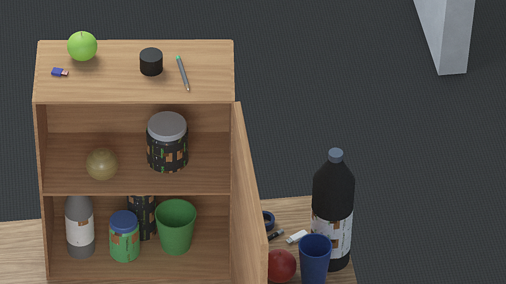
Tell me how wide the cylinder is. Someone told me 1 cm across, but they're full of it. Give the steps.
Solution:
Depth ≈ 359.6 cm
Edges: (139, 61), (162, 61)
Size in the image = 162 − 139 = 23 px
Focal length ≈ 1820 px
Actual size = depth × size in the image / focal length = 359.6 × 23 / 1820 = 4.5 cm
